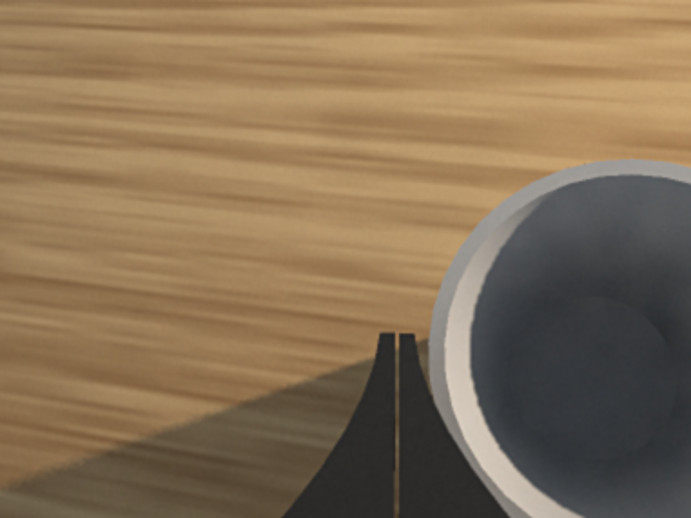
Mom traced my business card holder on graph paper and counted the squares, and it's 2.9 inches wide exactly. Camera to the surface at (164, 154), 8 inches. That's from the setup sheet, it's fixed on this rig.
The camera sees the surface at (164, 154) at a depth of 8 inches.
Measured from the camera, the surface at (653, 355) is 6 inches away.
